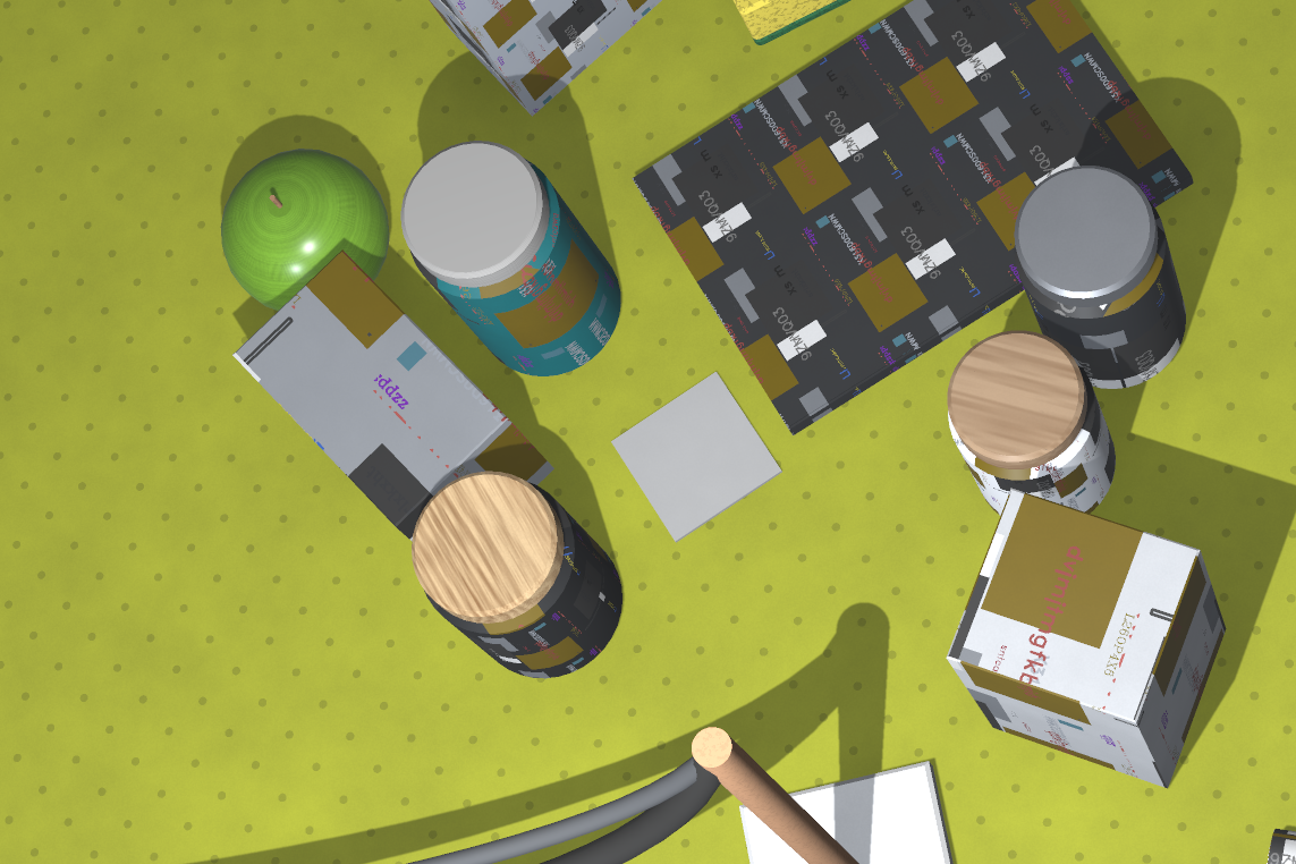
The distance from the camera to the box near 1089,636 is 4.4ft.
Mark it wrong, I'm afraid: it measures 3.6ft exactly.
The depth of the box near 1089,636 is 3.6ft.
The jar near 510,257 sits 3.8ft from the camera.
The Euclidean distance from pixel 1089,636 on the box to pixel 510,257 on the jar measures 0.8ft.
